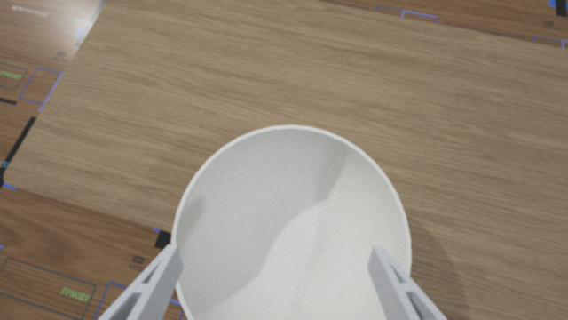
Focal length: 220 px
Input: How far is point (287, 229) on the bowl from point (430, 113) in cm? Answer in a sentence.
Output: From point (287, 229) on the bowl to point (430, 113) it is 19.2 centimeters.
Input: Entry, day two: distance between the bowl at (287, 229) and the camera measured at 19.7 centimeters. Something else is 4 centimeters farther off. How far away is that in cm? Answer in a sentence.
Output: Going by the figure you gave, it's 23.7 centimeters.
